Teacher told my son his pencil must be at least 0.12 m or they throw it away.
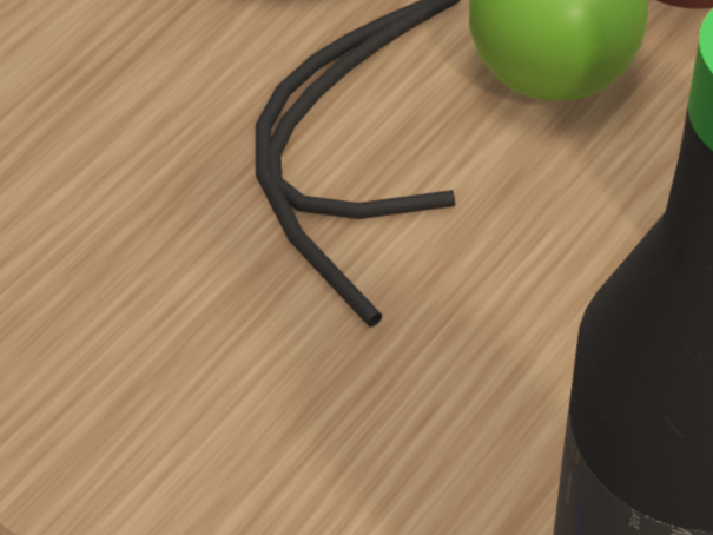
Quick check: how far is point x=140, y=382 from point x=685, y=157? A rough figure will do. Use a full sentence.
Taking depth into account, point x=140, y=382 and point x=685, y=157 are 0.26 m apart.
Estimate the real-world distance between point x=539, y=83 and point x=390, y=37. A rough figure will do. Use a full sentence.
Going straight from point x=539, y=83 to point x=390, y=37 covers 0.07 m.
